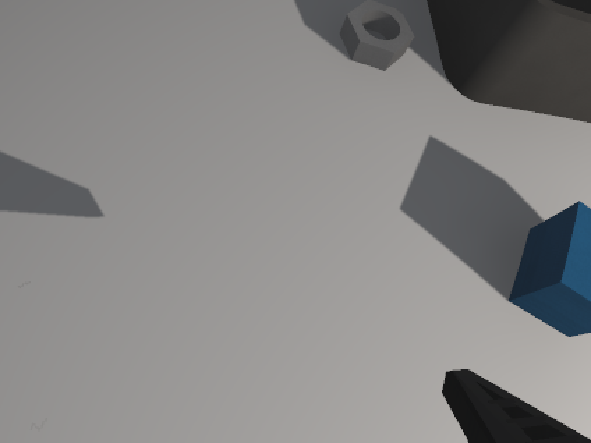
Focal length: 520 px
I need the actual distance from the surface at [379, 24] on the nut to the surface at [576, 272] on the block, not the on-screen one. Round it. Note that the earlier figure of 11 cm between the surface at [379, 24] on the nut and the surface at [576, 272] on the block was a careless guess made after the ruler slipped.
~13 cm
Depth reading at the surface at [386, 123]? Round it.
~20 cm
